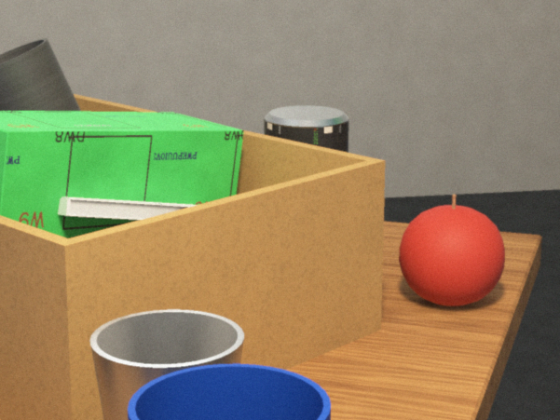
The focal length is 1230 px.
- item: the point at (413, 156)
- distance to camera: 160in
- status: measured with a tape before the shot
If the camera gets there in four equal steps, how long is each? 40in
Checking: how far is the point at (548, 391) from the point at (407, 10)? 66.2in
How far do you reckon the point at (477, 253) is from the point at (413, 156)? 122in
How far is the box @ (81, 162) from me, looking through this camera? 35.2in
